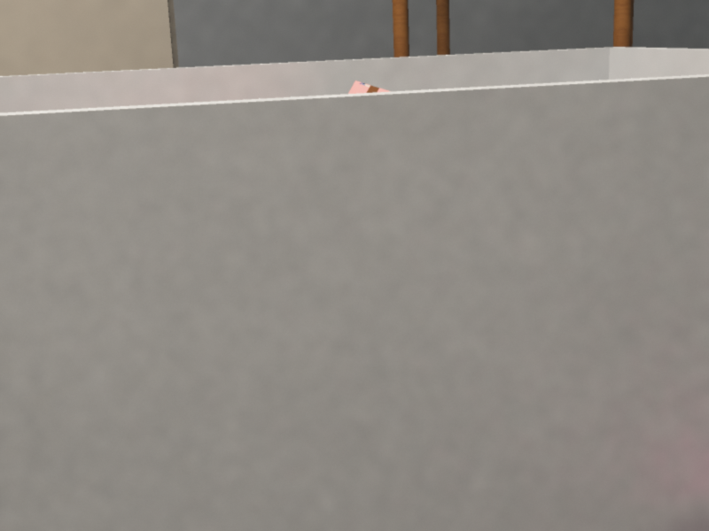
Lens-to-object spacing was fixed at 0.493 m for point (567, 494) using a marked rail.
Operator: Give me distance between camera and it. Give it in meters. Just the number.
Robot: 0.493
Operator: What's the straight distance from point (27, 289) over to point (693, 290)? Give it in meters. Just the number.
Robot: 0.326
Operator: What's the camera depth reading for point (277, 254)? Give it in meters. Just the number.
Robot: 0.431
